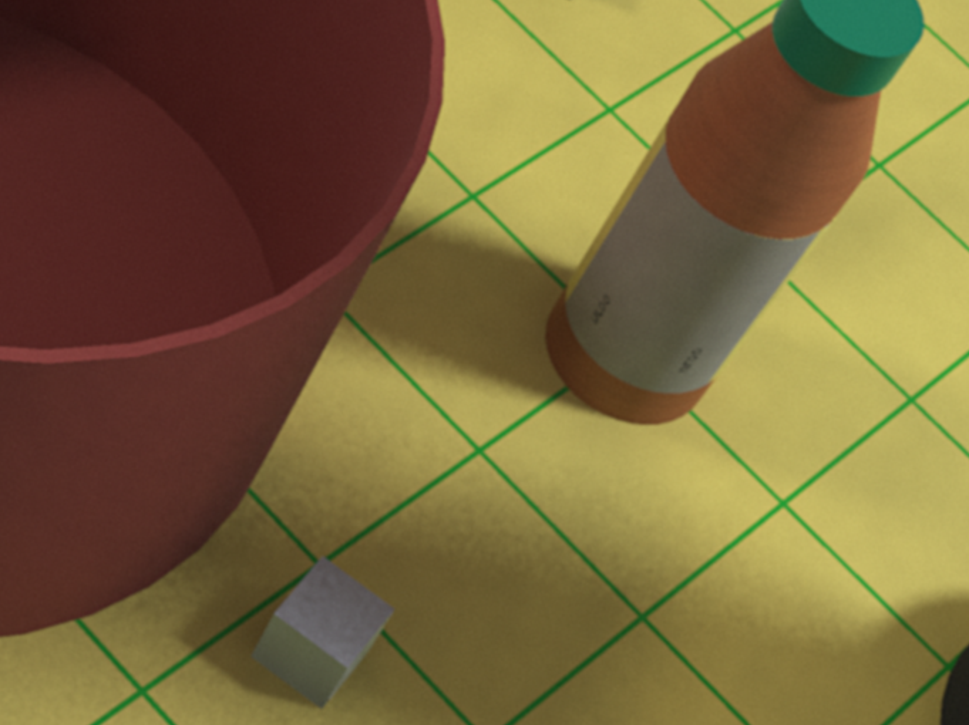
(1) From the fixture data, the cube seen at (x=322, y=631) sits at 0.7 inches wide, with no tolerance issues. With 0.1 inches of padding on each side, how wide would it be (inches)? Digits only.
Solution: 0.9
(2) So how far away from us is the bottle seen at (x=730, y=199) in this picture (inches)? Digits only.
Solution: 17.8
